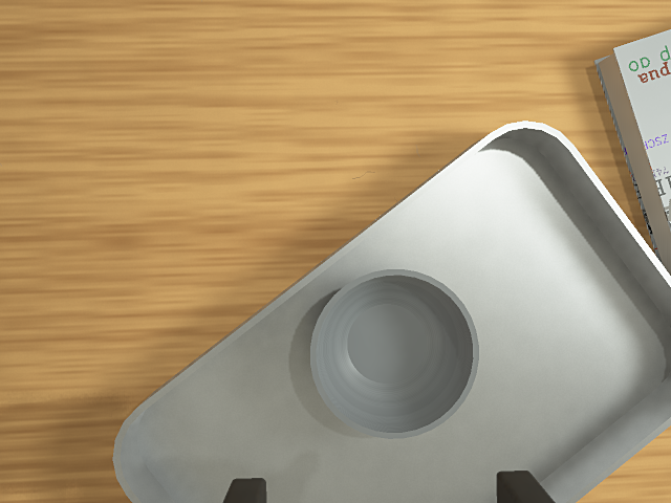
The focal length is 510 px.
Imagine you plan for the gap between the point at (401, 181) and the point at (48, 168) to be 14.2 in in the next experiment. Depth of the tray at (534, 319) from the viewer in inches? 11.4 in
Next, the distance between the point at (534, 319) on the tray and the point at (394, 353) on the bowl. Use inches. 3.2 in
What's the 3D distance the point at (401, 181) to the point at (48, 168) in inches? 7.5 in
